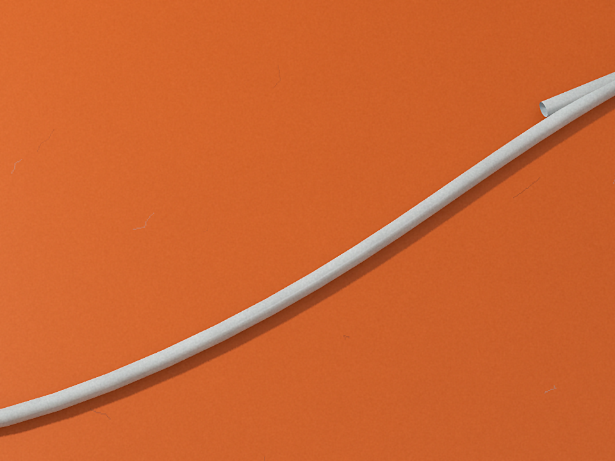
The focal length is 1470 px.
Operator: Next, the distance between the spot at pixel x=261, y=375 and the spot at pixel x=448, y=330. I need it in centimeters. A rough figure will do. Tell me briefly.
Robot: 7 cm or so.
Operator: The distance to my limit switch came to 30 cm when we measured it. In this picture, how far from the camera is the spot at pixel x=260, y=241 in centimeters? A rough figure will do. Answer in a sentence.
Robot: I'd say 55 cm.
